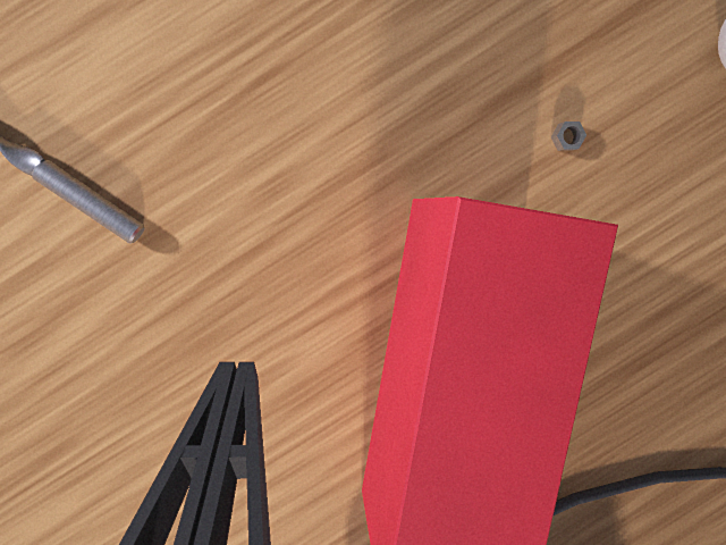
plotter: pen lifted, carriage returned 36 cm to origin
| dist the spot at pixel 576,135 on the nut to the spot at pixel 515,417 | 14.3 cm. |
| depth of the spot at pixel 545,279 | 17.1 cm. |
